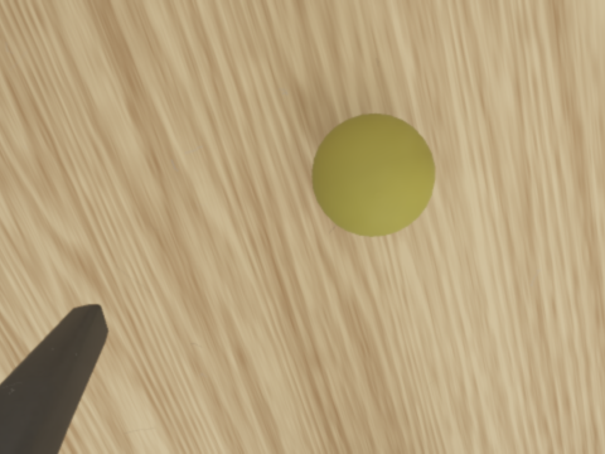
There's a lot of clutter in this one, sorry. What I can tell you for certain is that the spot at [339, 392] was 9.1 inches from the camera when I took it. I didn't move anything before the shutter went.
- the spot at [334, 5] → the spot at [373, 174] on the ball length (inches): 2.3
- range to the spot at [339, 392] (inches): 9.1
